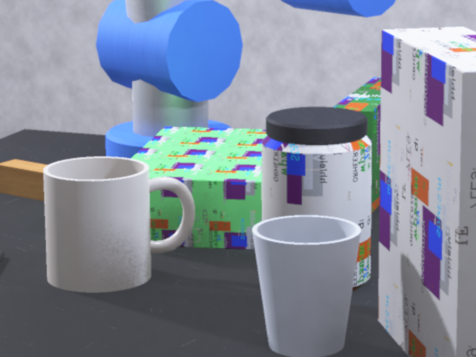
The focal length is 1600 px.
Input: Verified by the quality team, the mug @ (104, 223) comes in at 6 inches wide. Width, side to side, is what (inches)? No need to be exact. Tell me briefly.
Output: You said it's 6 inches.
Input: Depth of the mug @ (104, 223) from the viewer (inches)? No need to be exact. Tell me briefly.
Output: The camera is 62 inches from the mug @ (104, 223).
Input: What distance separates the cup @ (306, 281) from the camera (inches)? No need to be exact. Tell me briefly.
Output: Depth: 54 inches.
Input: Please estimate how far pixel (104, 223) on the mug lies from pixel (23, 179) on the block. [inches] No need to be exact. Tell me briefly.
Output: It comes to 16 inches.
